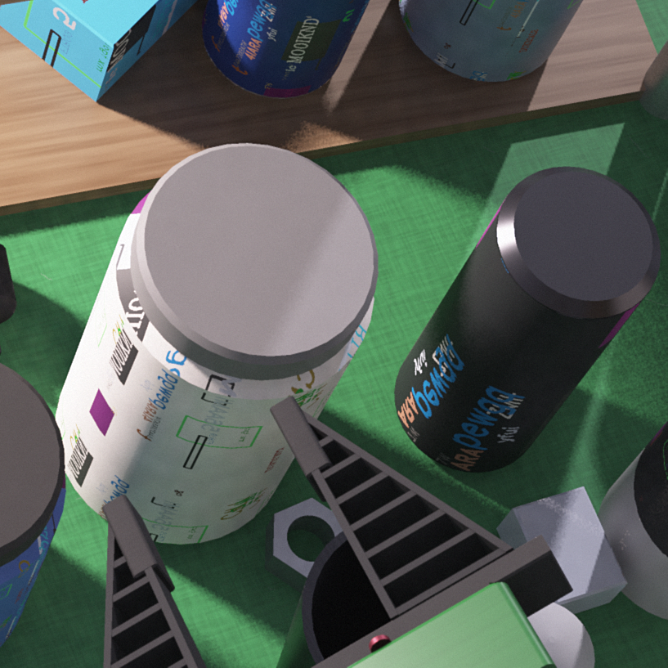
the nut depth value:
962 mm
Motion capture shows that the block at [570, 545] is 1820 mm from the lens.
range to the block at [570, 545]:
1820 mm
